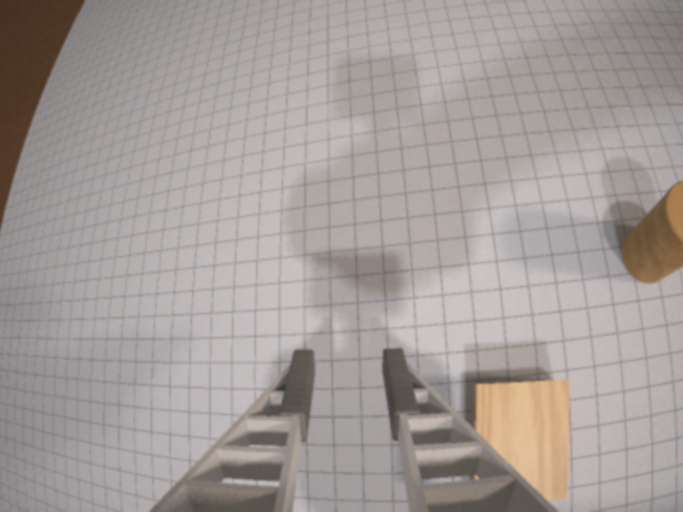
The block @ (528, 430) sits 17.9 centimeters from the camera.
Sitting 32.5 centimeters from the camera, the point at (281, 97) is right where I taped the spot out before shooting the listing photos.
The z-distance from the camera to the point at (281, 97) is 32.5 centimeters.
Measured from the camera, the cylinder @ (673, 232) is 15.6 centimeters away.
